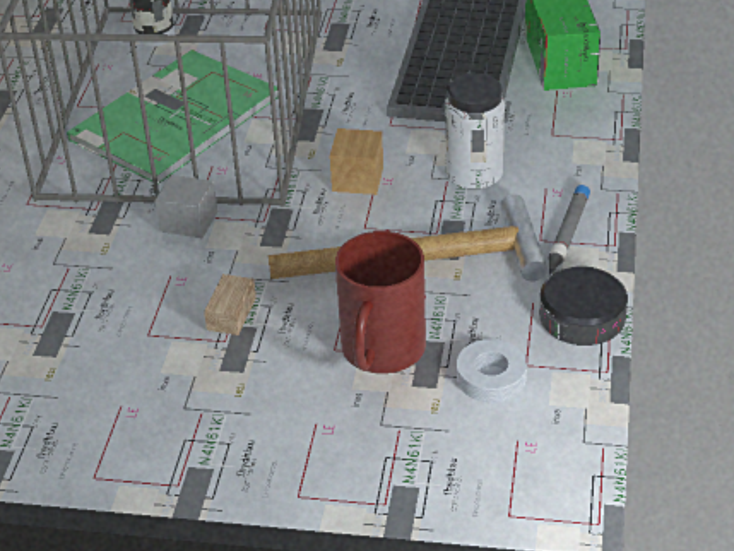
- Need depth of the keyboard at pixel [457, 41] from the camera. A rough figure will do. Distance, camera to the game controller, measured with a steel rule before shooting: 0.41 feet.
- 6 feet
